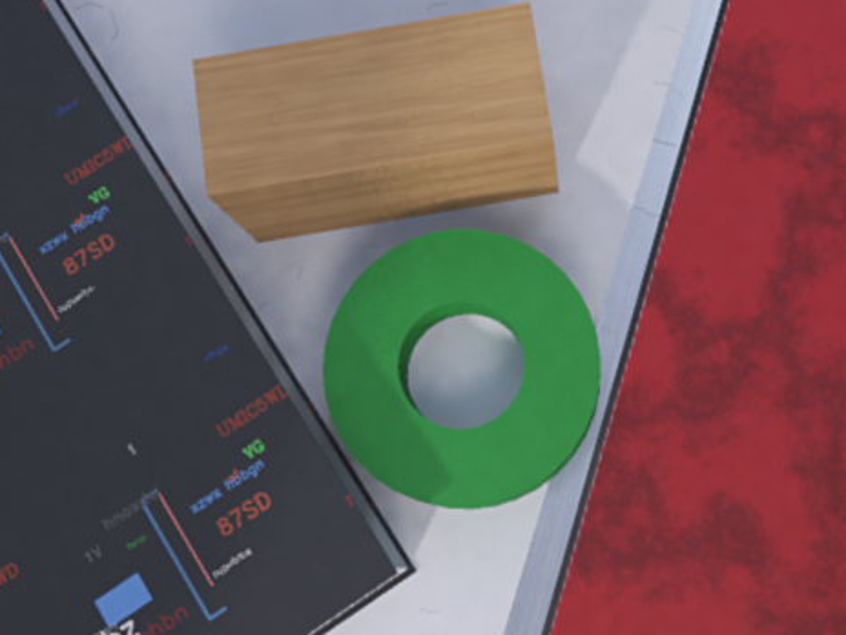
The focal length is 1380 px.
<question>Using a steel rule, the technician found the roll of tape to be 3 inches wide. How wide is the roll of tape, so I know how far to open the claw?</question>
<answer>You said it's 3 inches.</answer>
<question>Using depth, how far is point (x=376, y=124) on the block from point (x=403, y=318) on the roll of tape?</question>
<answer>It comes to 2 inches.</answer>
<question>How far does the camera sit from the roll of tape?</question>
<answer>15 inches from the camera.</answer>
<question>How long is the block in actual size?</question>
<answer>4 inches.</answer>
